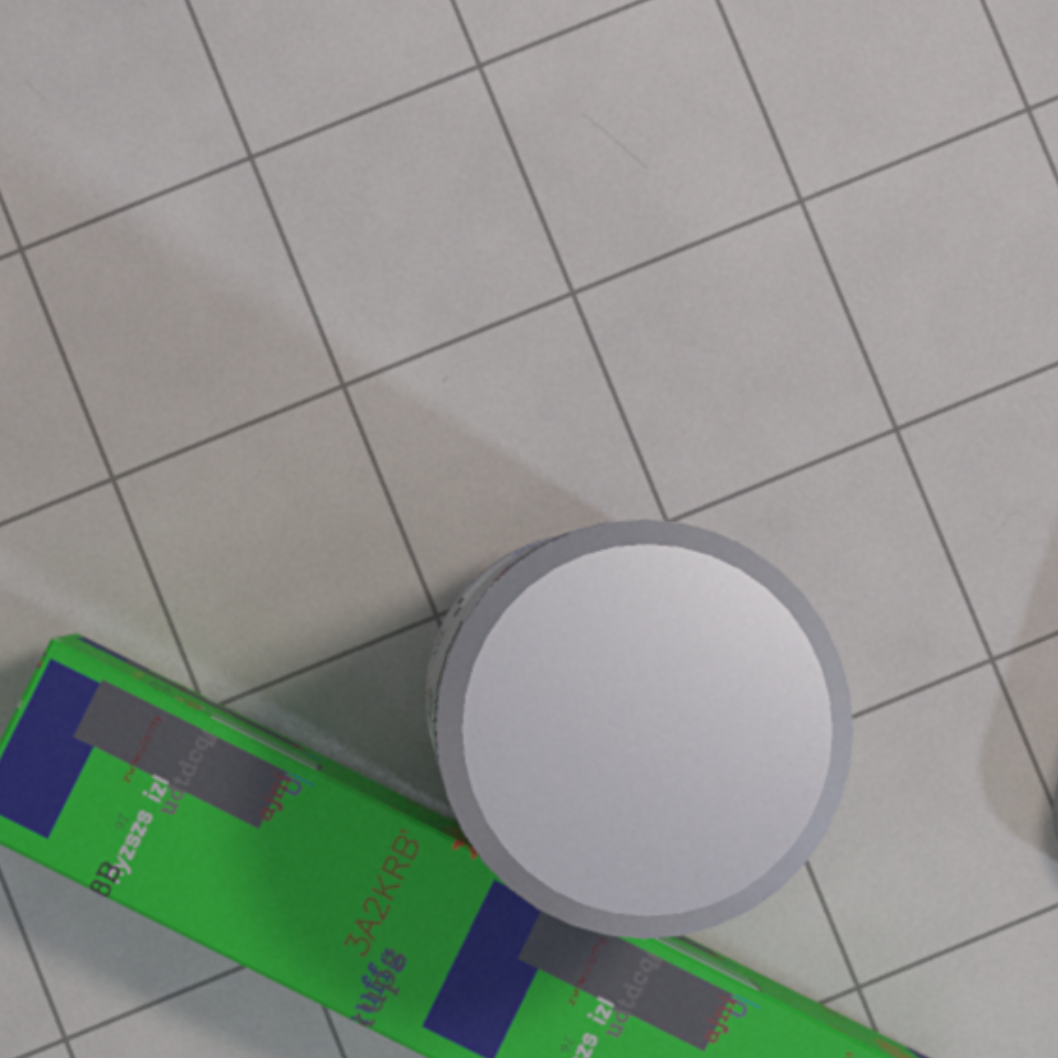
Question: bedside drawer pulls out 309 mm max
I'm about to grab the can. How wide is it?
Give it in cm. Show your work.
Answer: Depth ≈ 41.2 cm
Opposite edges: (443, 783), (843, 674)
Size in pixels = √((843 − 443)² + (783 − 674)²) = 415 px
Focal length ≈ 2620 px
Real size = depth × size in pixels / focal length = 41.2 × 415 / 2620 = 6.5 cm
